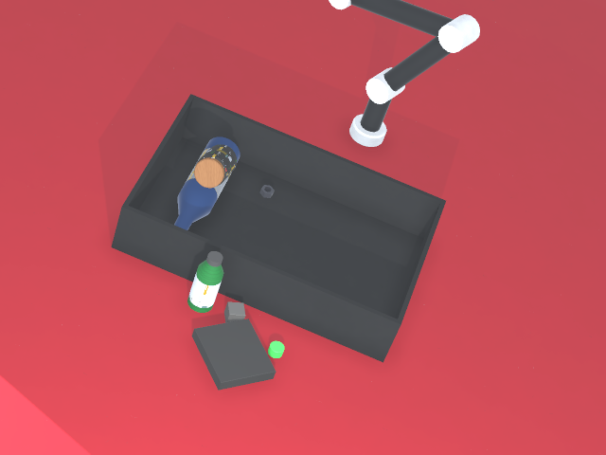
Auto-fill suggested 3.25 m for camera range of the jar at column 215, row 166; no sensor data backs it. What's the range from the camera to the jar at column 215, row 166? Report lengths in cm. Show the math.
True span ≈ 6.6 cm
Edges: (204, 154), (226, 177)
Apparent span = √((226 - 204)² + (177 - 154)²) = 32 px
Focal length ≈ 1540 px
Depth = focal length · true span / apparent span = 1540 · 6.6 / 32 = 317.6 cm
